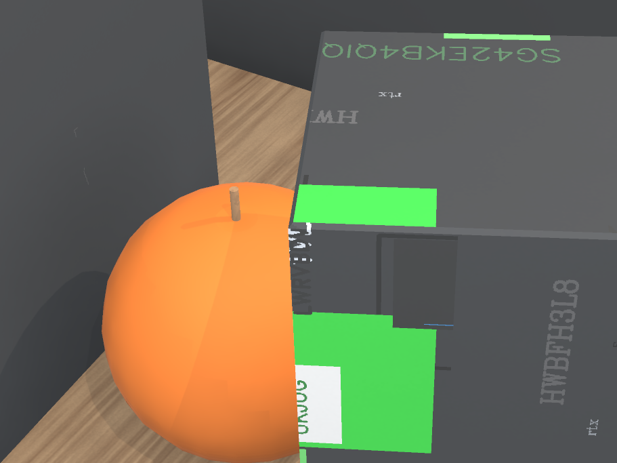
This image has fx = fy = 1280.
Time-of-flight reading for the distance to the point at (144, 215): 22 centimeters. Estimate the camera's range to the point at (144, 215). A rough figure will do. 22 centimeters
